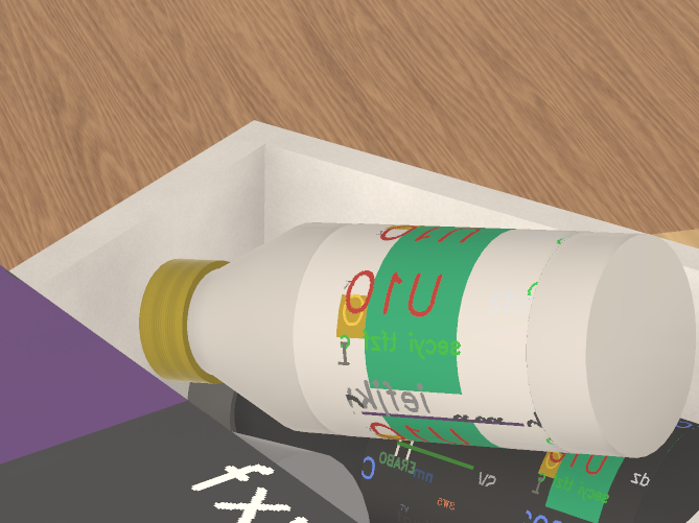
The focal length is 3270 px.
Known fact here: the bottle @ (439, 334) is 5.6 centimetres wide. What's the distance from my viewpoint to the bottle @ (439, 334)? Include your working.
Actual span ≈ 5.6 cm, as given
Edges: (411, 440), (423, 225)
Apparent span = sqrt((423 - 411)^2 + (440 - 225)^2) = 215 px
Distance from the camera = focal length * actual span / apparent span = 3270 * 5.6 / 215 = 85.2 cm
